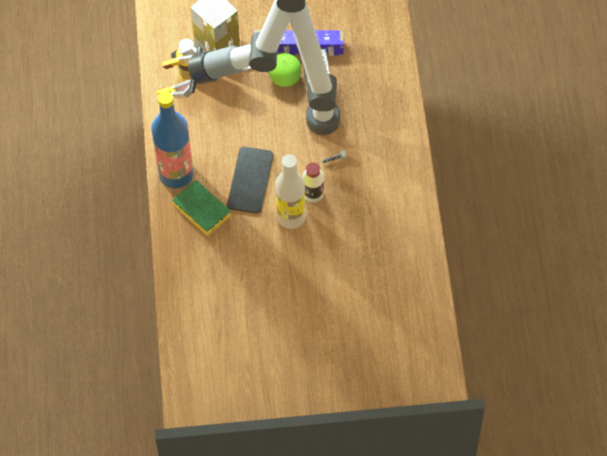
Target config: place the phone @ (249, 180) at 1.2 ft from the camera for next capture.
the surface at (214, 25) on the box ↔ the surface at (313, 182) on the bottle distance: 1.3 ft
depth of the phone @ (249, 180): 13.4 ft
